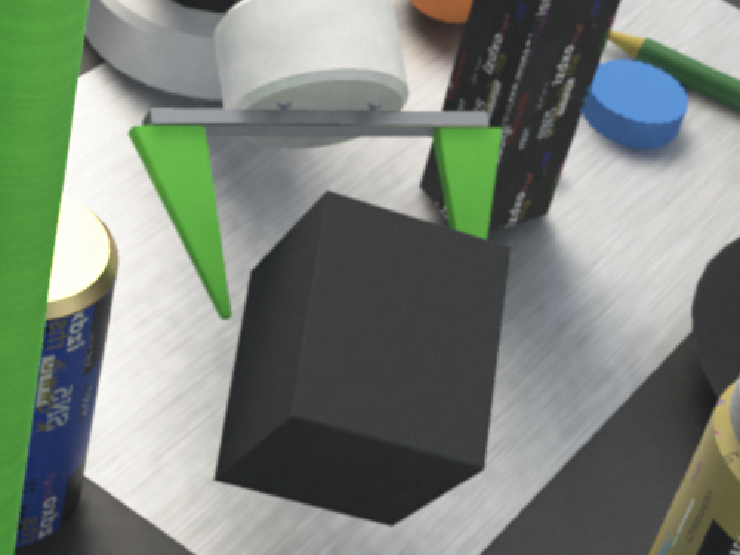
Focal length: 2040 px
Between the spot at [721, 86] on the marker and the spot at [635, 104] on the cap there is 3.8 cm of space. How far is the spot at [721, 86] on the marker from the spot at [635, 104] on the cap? 3.8 cm.
